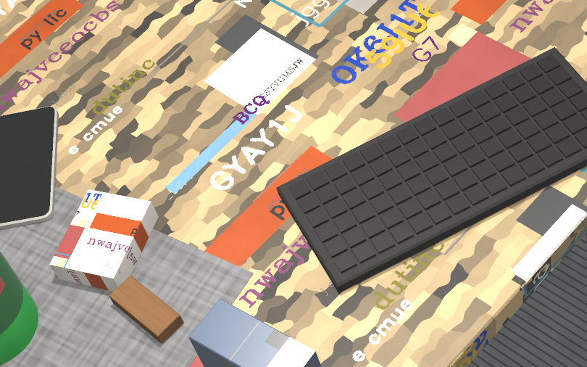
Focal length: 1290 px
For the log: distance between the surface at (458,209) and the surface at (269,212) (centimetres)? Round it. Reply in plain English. The direct distance between the surface at (458,209) and the surface at (269,212) works out to 18 cm.
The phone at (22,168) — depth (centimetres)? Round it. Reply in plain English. The phone at (22,168) has a depth from the camera of 130 cm.
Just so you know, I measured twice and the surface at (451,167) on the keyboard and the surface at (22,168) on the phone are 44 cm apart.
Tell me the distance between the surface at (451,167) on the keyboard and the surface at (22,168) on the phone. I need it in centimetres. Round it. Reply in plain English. In the real scene, the surface at (451,167) on the keyboard and the surface at (22,168) on the phone are separated by 44 cm, point to point.
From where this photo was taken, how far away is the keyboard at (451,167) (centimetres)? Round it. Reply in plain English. The keyboard at (451,167) sits 120 cm from the camera.
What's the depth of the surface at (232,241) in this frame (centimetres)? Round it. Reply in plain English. The camera is separated from the surface at (232,241) by 122 cm.
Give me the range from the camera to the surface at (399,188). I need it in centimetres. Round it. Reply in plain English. The distance from the camera to the surface at (399,188) is 119 cm.
